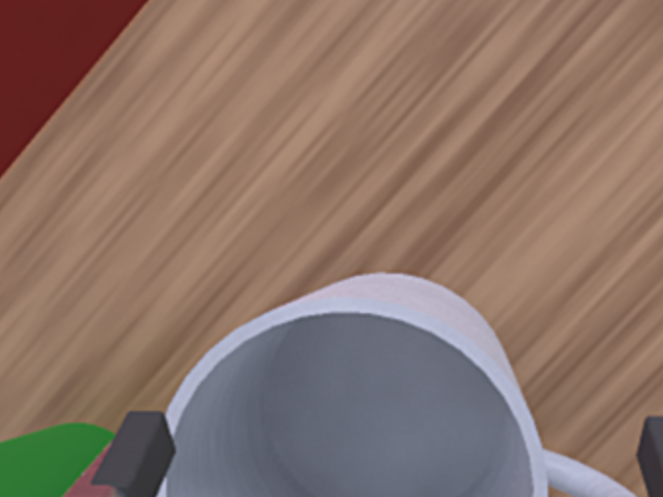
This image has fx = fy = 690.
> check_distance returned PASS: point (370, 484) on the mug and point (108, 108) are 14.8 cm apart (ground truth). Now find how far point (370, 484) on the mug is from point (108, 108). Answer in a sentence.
A straight line from point (370, 484) on the mug to point (108, 108) would be 14.8 cm long.
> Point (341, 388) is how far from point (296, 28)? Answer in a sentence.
The Euclidean distance from point (296, 28) to point (341, 388) measures 11.5 cm.
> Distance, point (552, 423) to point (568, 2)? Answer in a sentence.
A straight line from point (552, 423) to point (568, 2) would be 13.4 cm long.
